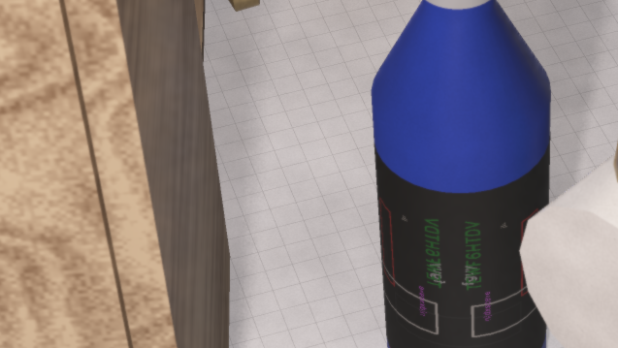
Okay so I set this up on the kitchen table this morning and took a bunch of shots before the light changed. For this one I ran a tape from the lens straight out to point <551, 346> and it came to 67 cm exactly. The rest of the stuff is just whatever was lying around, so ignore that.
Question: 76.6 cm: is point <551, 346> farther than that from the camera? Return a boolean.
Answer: False

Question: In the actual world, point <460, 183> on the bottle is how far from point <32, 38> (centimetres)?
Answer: 18

